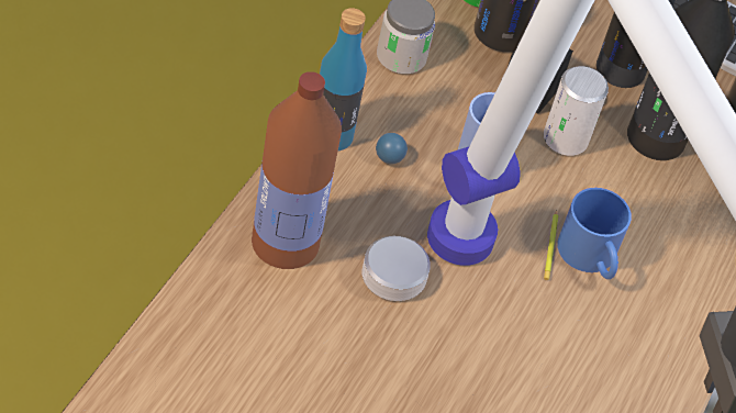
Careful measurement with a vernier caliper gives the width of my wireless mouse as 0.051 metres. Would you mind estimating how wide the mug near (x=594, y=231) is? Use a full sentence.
Width-wise, the mug near (x=594, y=231) comes in at 0.08 metres.
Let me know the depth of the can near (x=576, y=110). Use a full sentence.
The can near (x=576, y=110) is at a depth of 2.3 metres.
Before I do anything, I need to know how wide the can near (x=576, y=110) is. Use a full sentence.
The span of the can near (x=576, y=110) from edge to edge is 0.06 metres.
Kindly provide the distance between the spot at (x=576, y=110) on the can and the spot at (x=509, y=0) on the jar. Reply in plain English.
Straight-line distance, the spot at (x=576, y=110) on the can to the spot at (x=509, y=0) on the jar: 0.21 metres.
